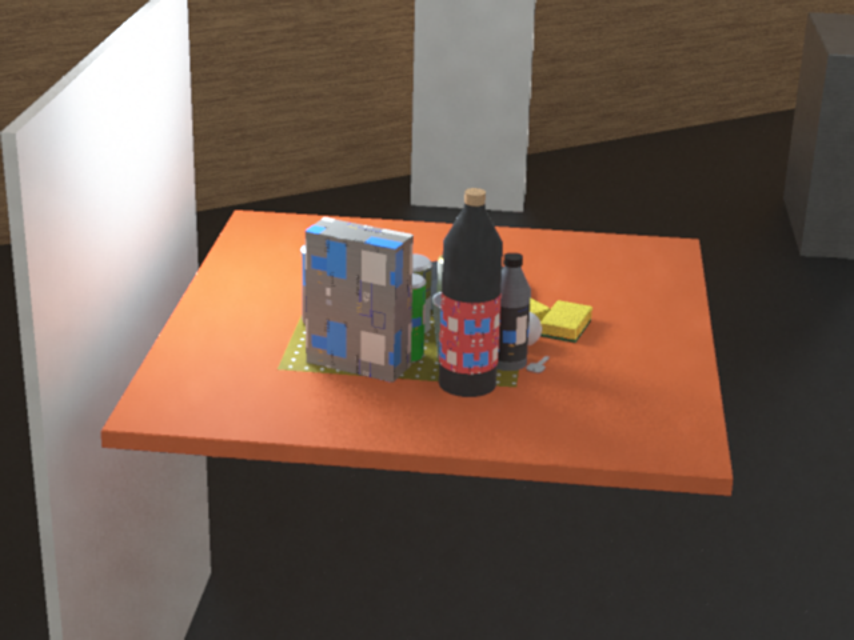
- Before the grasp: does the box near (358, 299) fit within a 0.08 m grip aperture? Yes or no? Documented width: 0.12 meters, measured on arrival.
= No
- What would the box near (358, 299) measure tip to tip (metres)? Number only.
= 0.17
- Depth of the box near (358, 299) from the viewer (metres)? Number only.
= 1.71
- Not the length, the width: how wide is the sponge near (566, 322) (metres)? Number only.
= 0.05
